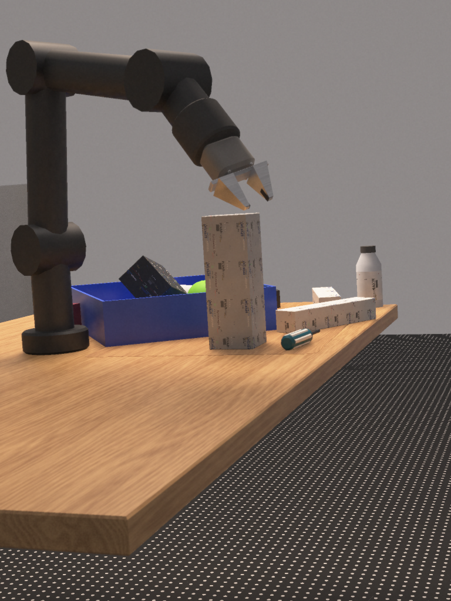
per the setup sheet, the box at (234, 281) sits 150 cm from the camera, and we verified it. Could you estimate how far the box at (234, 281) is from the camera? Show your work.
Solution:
Depth ≈ 150.0 cm (given)
There's nothing to calculate: the depth is 150.0 cm.
